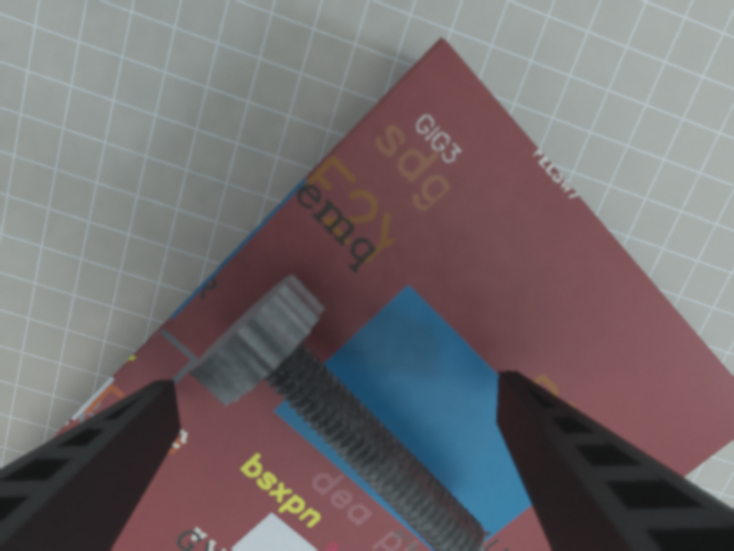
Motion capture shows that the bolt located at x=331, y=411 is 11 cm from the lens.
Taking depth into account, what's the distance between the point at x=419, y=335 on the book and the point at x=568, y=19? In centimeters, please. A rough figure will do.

Straight line: 11 cm.

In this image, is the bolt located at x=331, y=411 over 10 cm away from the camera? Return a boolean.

True

